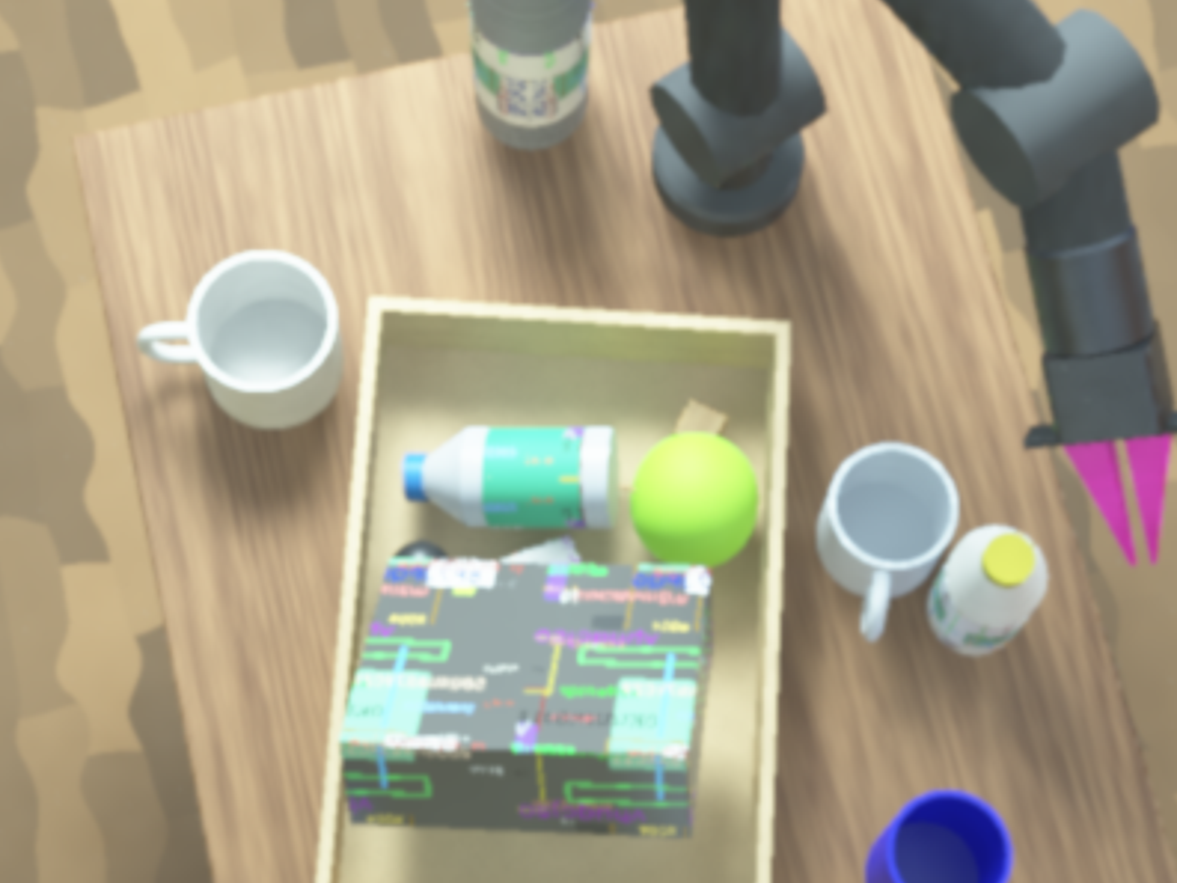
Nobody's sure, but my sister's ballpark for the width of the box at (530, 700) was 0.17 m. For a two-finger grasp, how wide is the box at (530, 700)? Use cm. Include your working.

Depth: about 147.4 cm
Edges: (354, 688), (704, 703)
Apparent span = sqrt((704 - 354)^2 + (703 - 688)^2) = 350 px
Focal length: about 2670 px
Real span = depth * apparent span / focal length = 147.4 * 350 / 2670 = 19.3 cm
